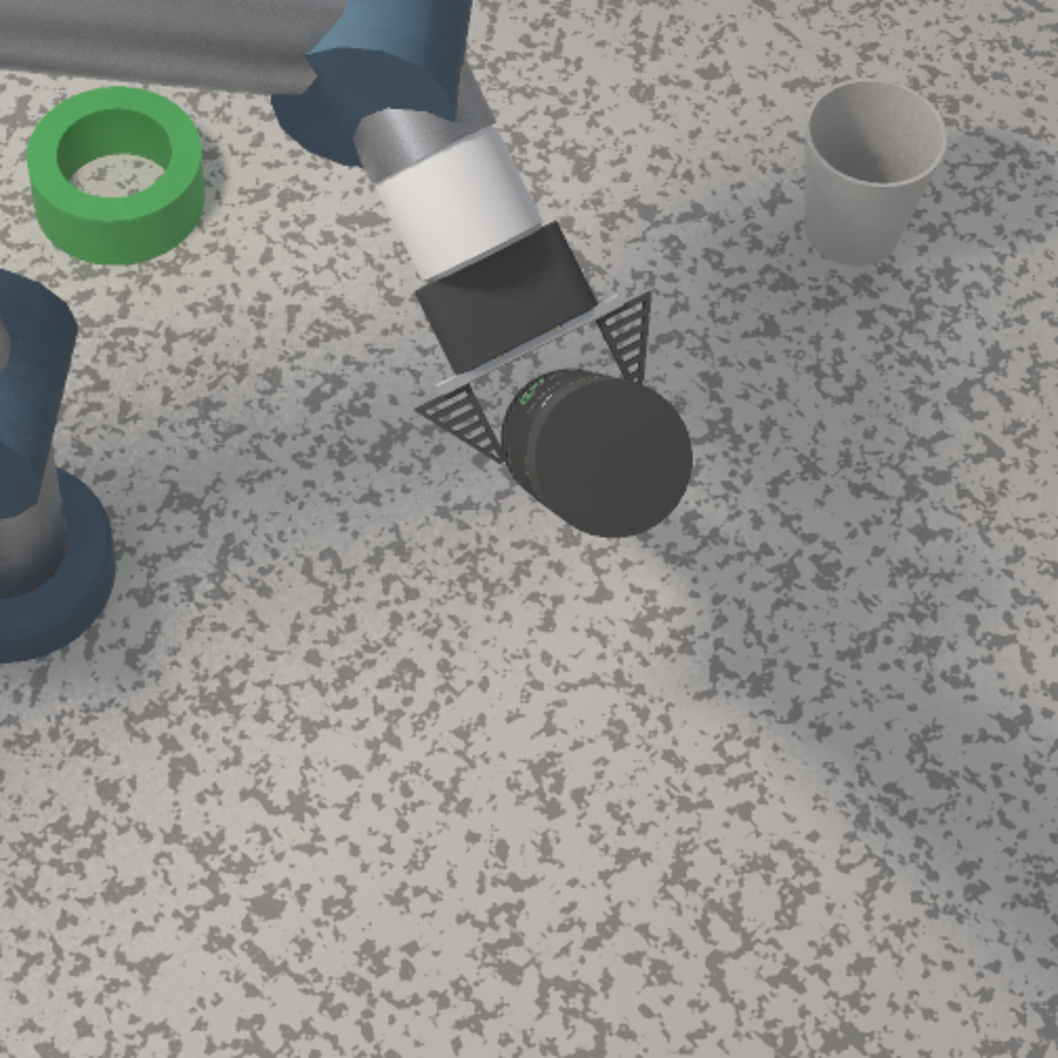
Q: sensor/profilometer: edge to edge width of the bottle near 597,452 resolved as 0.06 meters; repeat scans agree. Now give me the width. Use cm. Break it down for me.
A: True span ≈ 6.0 cm (from the question)
So the width is 6.0 cm.
